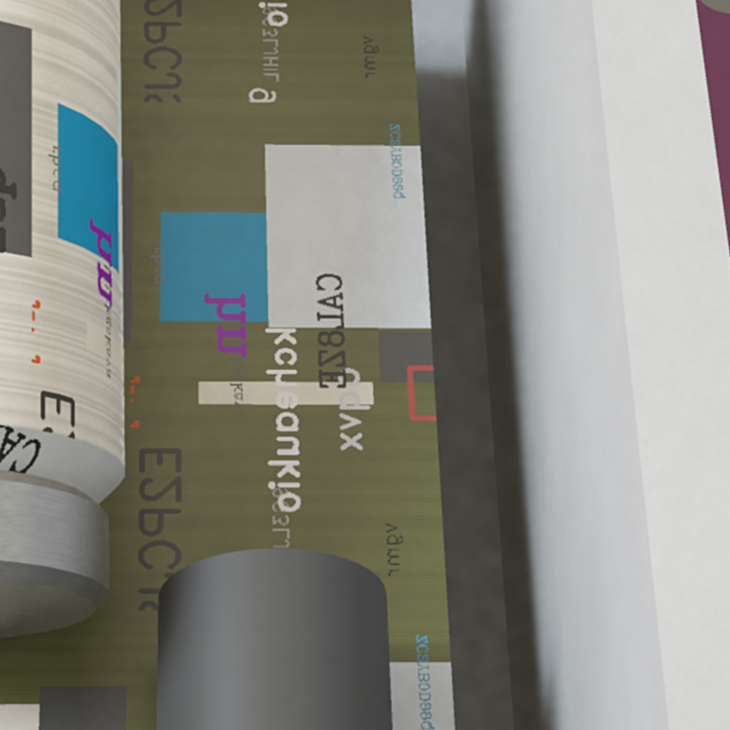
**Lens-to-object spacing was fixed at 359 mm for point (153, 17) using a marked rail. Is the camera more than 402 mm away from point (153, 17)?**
No.

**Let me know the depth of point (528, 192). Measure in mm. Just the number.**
328

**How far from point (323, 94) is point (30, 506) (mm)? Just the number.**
108

